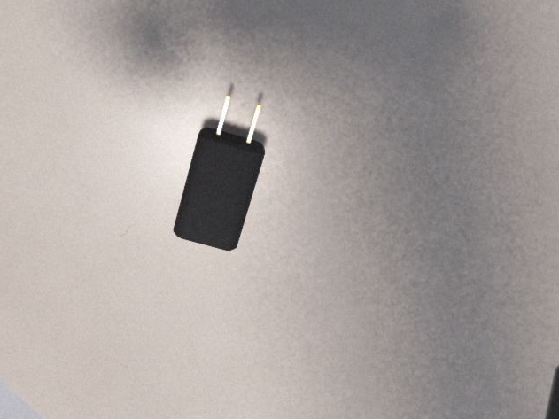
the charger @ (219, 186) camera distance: 234 millimetres
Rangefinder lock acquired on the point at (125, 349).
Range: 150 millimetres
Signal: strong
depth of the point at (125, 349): 150 millimetres
